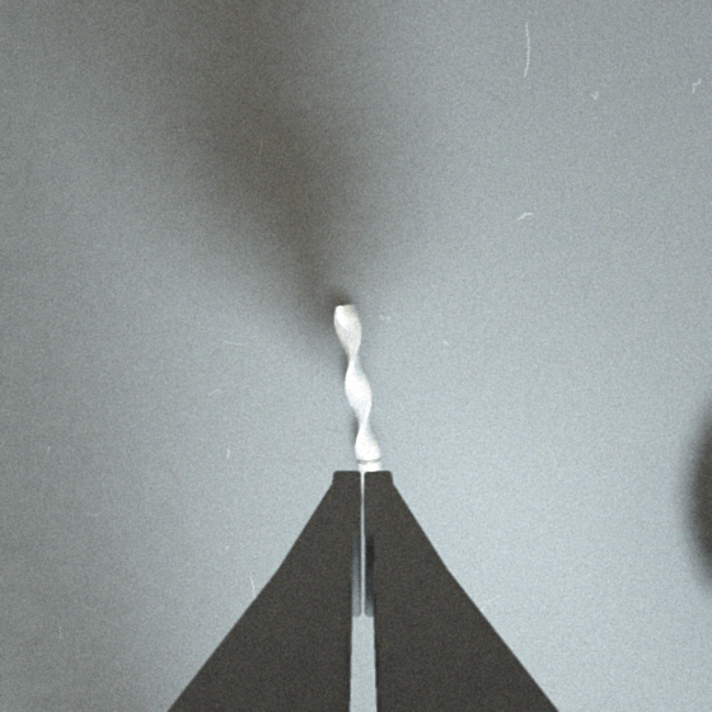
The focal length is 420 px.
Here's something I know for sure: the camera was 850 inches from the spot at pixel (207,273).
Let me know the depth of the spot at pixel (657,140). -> 5.9 inches.
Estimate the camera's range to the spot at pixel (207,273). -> Roughly 6.8 inches. The 850 inches figure must have the wrong number or unit.
